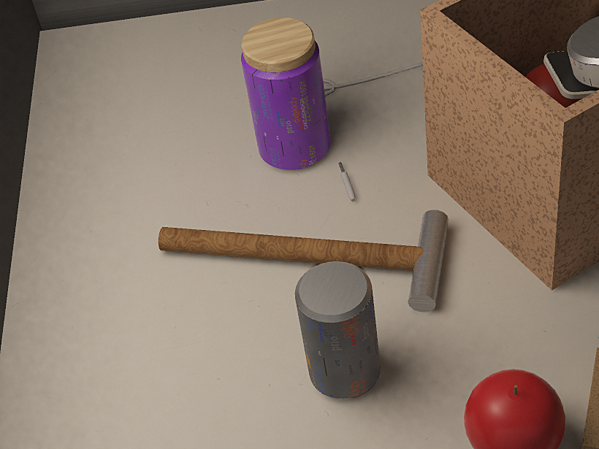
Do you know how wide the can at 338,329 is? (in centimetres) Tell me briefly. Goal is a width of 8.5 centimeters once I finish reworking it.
It measures about 6.4 centimeters.
